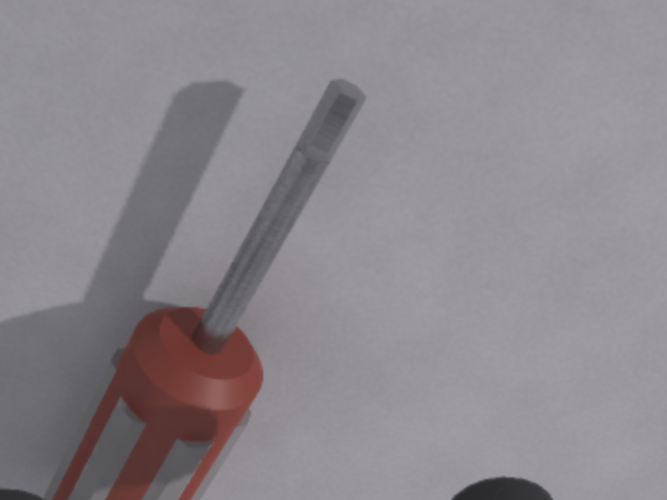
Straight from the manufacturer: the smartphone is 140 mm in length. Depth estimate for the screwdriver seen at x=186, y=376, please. 115 mm
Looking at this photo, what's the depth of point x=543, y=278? 129 mm
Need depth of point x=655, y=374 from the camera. 140 mm
